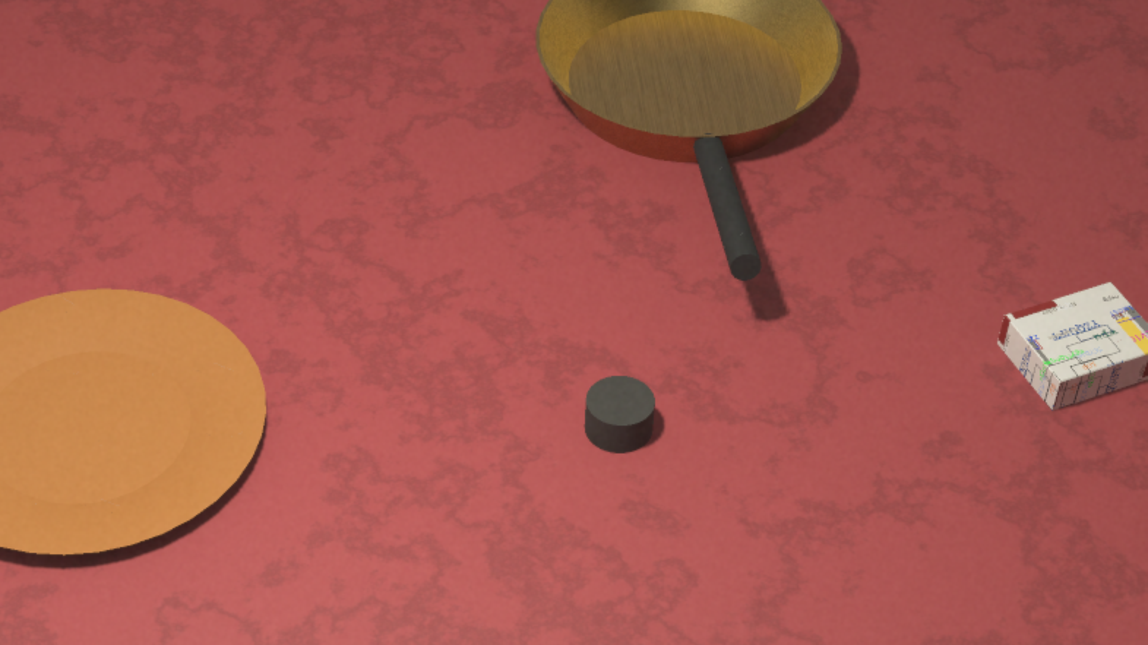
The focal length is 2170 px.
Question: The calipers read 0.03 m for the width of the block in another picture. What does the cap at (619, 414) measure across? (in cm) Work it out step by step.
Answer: Distance ≈ 146.5 cm
Opposite edges: (585, 414), (652, 414)
Size in the image = 652 - 585 = 67 px
Actual size = distance · size in the image / focal length = 146.5 · 67 / 2170 = 4.5 cm
